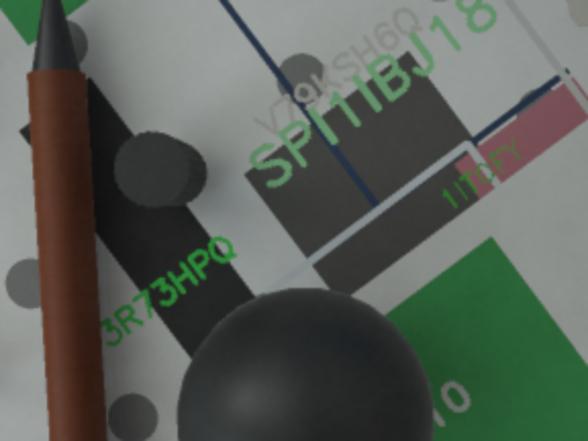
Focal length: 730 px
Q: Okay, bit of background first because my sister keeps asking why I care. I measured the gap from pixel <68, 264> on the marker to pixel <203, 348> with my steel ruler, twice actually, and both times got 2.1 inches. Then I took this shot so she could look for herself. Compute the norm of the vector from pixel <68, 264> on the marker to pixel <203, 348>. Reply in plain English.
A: It's 2.1 inches.
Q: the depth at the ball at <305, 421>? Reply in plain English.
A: 6.3 inches from the camera.
